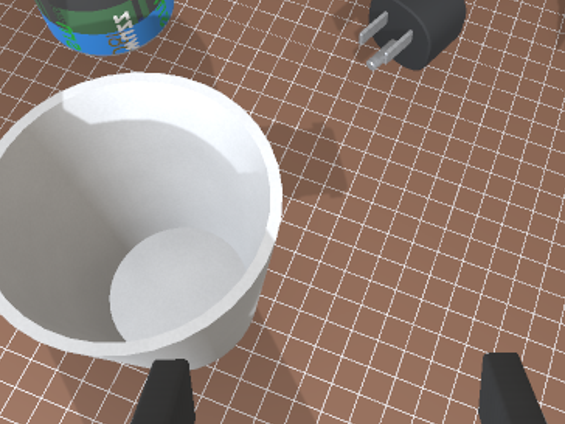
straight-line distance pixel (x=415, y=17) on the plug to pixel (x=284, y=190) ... 3.2 in
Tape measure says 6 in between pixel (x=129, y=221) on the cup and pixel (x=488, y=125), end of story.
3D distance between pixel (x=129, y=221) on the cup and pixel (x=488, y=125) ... 6 in
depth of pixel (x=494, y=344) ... 9.9 in
